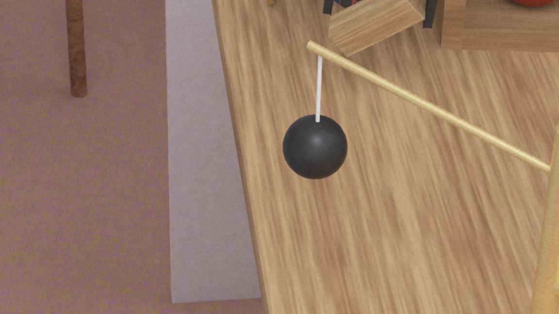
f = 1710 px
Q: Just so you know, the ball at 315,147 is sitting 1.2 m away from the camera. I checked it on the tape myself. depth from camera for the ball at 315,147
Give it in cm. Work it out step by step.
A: Distance from the camera = 120.0 cm, as given
Answer: 120.0 cm
